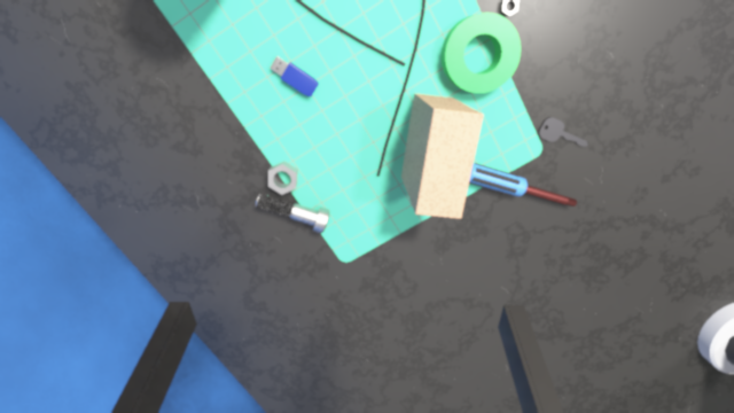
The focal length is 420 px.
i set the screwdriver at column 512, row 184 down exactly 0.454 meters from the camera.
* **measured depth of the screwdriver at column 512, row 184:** 0.454 meters
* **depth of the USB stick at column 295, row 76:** 0.415 meters
